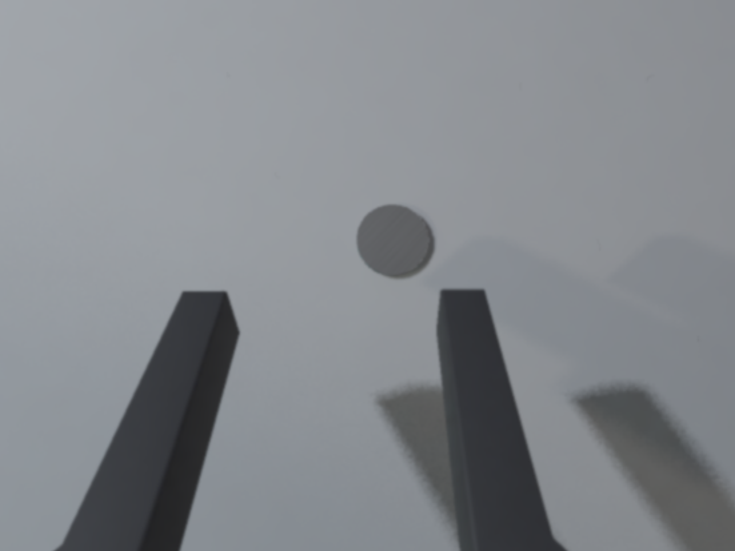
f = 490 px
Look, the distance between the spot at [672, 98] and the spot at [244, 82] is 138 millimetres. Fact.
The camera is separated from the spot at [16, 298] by 150 millimetres.
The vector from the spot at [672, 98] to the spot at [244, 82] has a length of 138 millimetres.
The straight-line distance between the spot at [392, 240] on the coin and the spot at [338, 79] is 55 millimetres.
